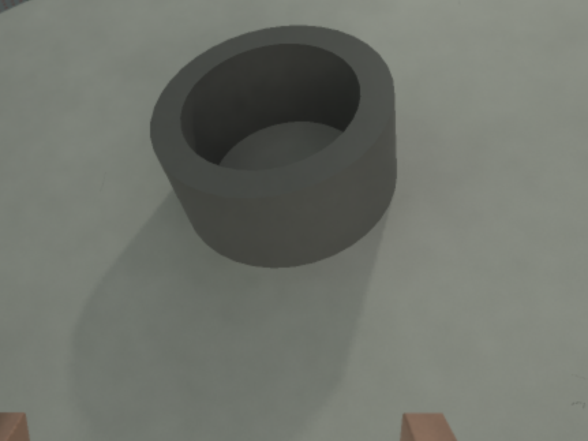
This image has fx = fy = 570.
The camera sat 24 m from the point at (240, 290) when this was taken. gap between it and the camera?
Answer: I think there's been a mix-up: it looks like 24.2 cm, not 24 m.
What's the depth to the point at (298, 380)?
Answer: 21.4 cm.
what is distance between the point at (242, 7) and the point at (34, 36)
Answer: 14.9 cm.
